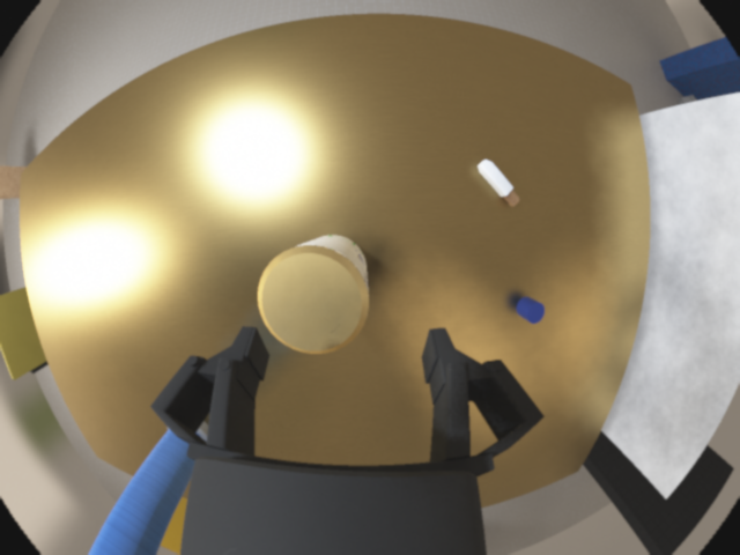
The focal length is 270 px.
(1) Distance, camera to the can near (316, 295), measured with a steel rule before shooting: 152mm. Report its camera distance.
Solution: 152mm
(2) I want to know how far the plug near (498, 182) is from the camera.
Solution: roughly 249mm
